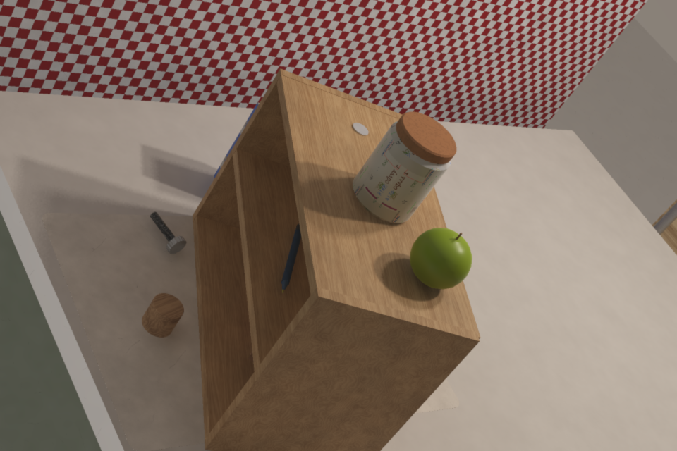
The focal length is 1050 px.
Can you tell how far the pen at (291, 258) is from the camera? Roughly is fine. 1.4 meters.
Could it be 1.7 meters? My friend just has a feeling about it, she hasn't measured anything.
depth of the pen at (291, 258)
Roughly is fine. 1.4 meters.
